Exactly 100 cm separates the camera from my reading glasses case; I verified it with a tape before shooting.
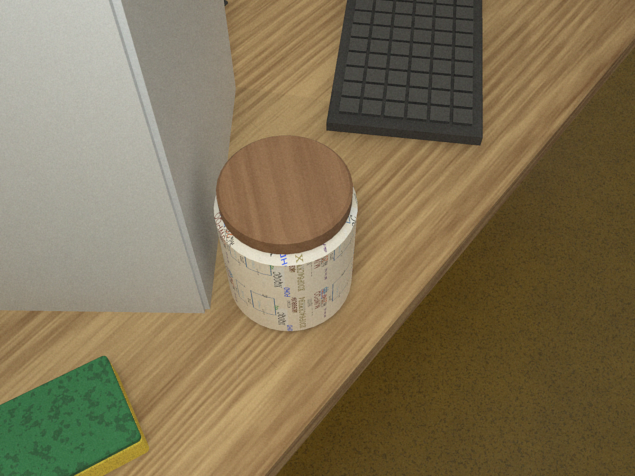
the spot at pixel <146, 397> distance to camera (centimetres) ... 45
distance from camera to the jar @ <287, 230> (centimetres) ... 38
